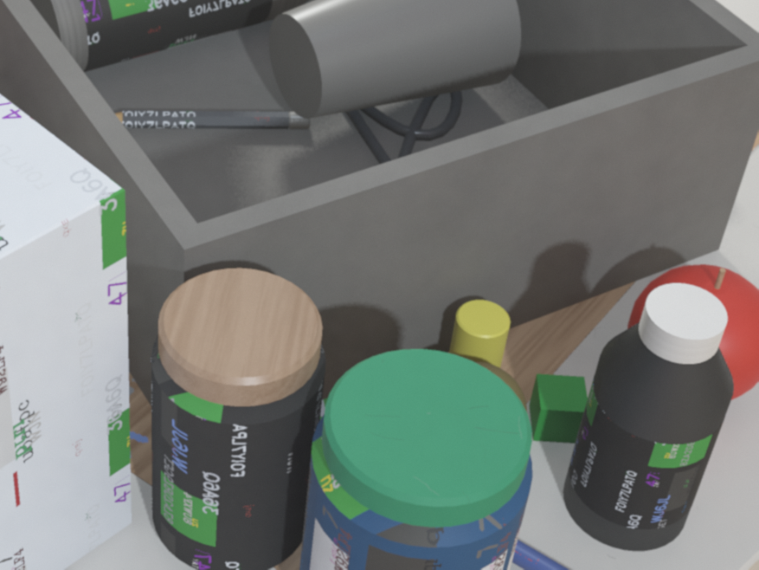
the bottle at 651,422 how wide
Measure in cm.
5

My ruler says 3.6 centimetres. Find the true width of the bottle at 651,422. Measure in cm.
3.6

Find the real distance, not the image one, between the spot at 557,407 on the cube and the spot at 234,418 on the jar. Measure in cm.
13

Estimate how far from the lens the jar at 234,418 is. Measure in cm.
40.2

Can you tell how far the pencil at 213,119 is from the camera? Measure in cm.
59.7

